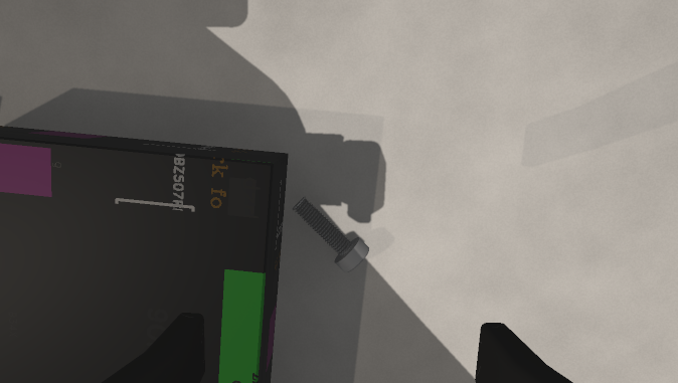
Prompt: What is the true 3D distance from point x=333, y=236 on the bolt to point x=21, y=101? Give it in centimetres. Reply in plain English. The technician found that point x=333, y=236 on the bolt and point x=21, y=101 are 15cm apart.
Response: Going straight from point x=333, y=236 on the bolt to point x=21, y=101 covers 15cm.

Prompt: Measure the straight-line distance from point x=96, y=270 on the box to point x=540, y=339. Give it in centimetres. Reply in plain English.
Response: The straight-line distance between point x=96, y=270 on the box and point x=540, y=339 is 19cm.

